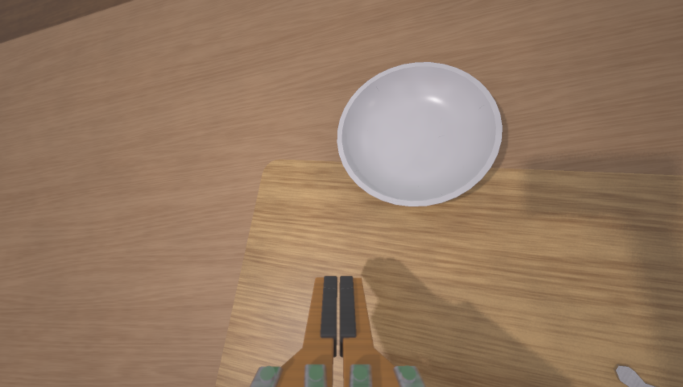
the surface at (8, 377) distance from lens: 210 mm.
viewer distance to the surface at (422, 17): 211 mm.
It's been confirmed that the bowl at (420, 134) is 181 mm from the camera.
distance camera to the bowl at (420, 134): 181 mm.
